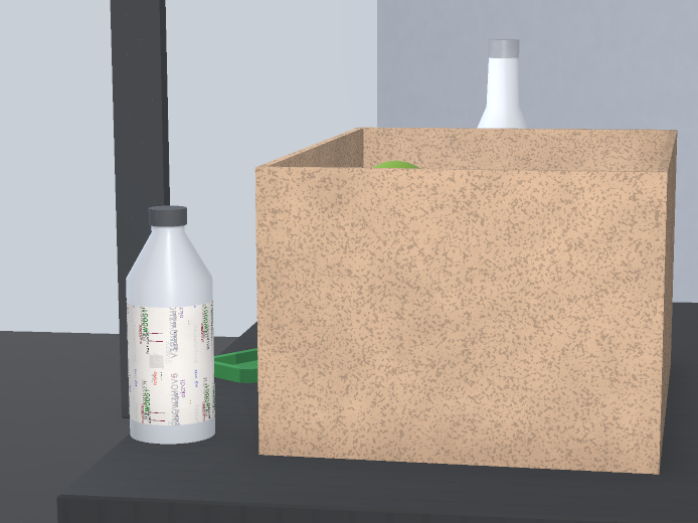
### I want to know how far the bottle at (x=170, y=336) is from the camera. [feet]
4.5 ft

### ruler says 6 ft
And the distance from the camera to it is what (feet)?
6 ft

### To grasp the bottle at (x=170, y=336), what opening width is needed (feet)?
0.3 ft

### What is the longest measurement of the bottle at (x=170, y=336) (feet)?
0.8 ft

